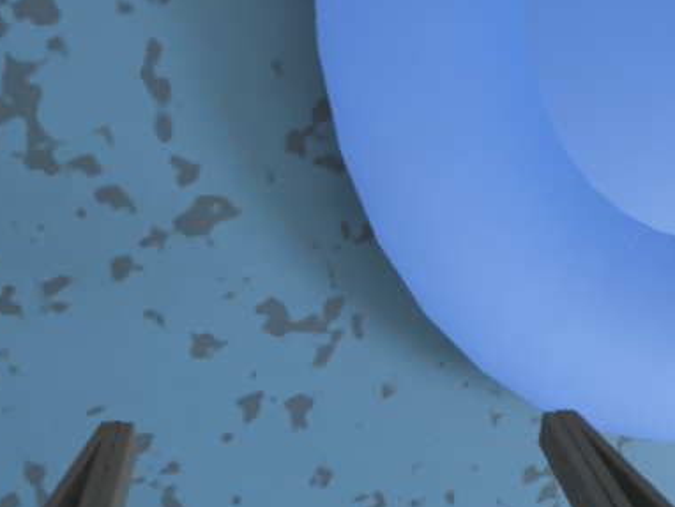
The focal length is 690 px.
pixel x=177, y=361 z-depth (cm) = 13.8
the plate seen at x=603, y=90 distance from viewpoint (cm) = 14.6
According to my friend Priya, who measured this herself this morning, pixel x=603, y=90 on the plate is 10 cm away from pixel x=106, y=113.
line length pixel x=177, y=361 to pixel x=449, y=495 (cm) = 7.5
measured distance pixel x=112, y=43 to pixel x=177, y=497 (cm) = 9.4
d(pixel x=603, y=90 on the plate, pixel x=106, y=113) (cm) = 10
